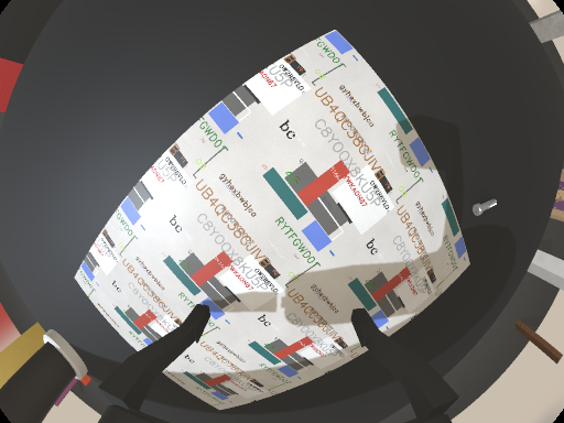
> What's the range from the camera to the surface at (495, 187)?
That's 11.9 centimetres.
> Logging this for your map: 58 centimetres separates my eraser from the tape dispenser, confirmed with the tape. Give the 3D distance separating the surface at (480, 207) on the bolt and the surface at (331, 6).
Straight line: 18.2 centimetres.
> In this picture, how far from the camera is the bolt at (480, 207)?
Roughly 11.3 centimetres from the viewpoint.
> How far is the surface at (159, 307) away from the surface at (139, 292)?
I get 2 centimetres.
